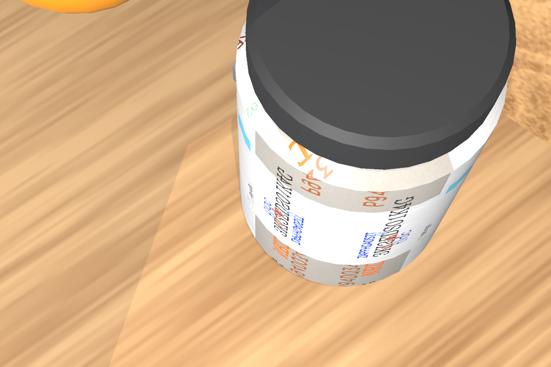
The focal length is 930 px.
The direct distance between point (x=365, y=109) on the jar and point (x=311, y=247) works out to 2.8 inches.
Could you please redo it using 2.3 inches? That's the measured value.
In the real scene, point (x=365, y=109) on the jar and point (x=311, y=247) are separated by 2.3 inches, point to point.
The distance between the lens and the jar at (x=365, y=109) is 6.4 inches.
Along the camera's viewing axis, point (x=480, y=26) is 6.7 inches out.
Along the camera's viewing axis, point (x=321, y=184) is 7 inches out.
